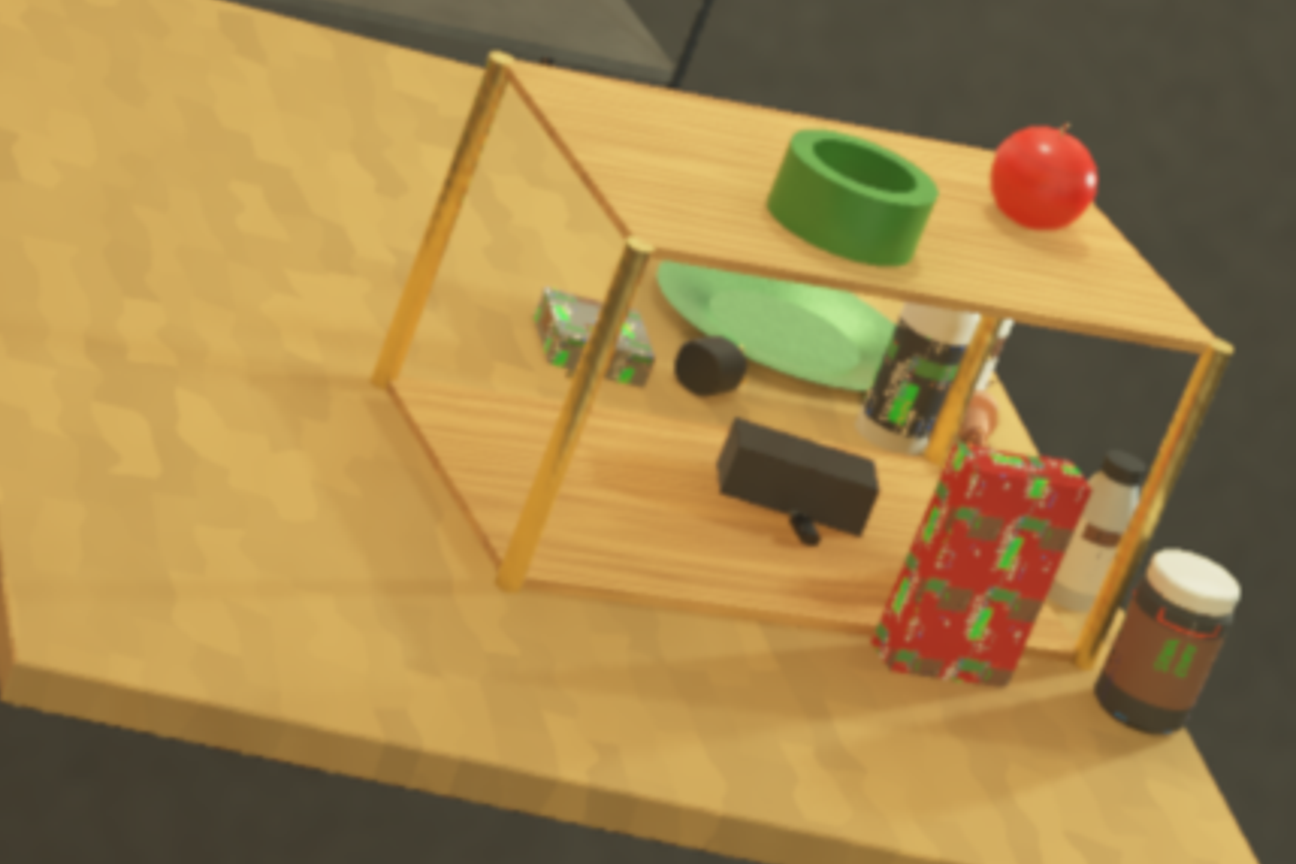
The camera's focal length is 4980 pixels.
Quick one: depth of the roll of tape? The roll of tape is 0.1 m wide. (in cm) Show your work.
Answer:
Actual size = 10.0 cm (given)
Endpoints: (780, 169), (923, 226)
Apparent size = √((923 - 780)² + (226 - 169)²) = 154 px
Distance from the camera = focal length × actual size / apparent size = 4980 × 10.0 / 154 = 323.4 cm
